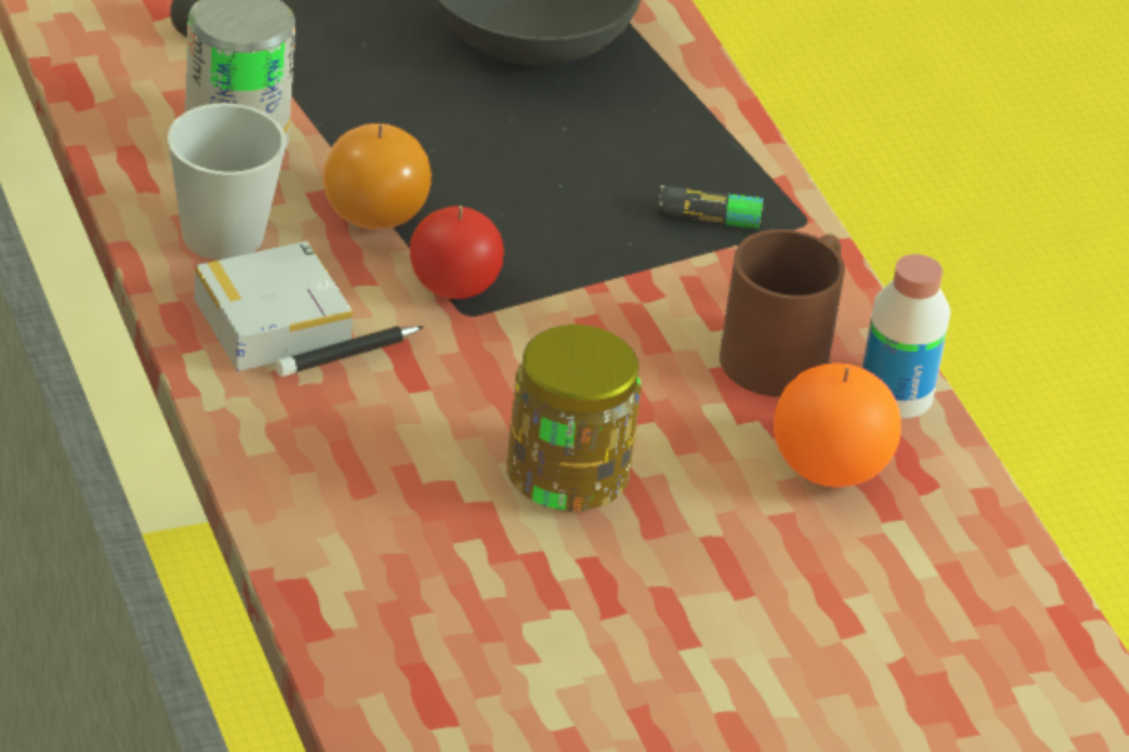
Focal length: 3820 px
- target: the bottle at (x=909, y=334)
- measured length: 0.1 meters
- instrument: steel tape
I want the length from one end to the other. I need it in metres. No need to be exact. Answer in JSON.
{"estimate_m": 0.1}
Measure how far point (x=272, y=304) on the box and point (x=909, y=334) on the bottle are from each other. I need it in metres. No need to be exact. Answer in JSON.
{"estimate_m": 0.4}
